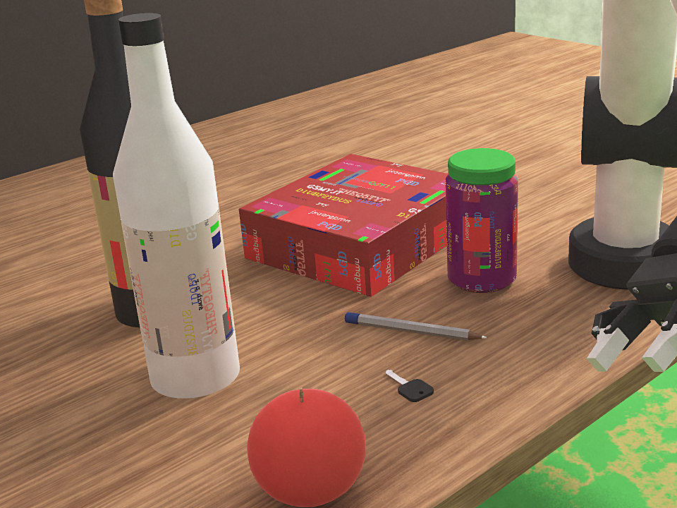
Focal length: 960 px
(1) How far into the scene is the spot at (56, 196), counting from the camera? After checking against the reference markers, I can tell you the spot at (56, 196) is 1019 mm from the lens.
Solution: 1019 mm
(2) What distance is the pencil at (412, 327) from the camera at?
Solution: About 709 mm
